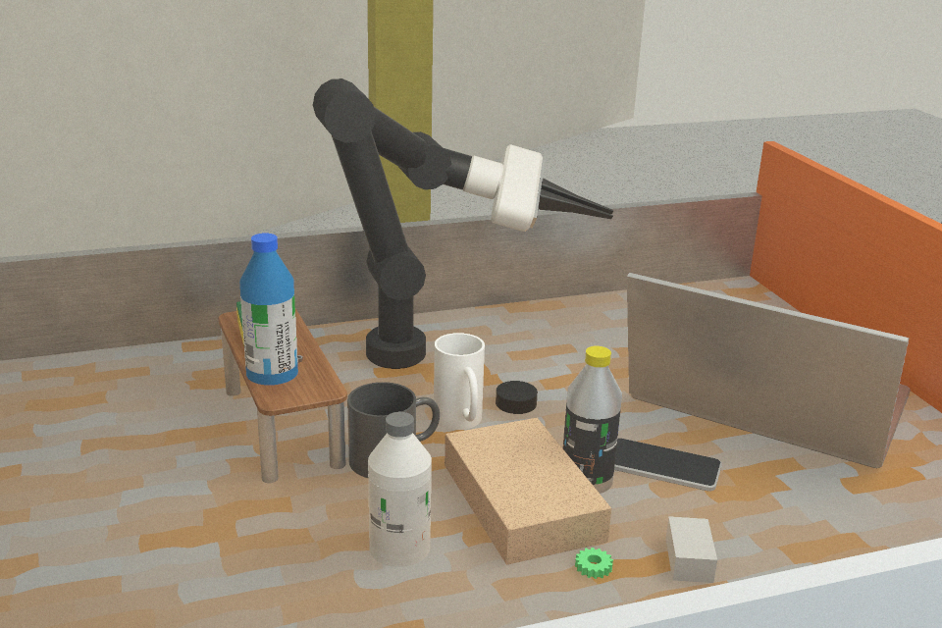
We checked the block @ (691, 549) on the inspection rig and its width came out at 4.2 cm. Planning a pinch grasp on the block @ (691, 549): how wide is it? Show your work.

Actual size ≈ 4.2 cm (given)
No estimate is needed, so the answer is 4.2 cm.
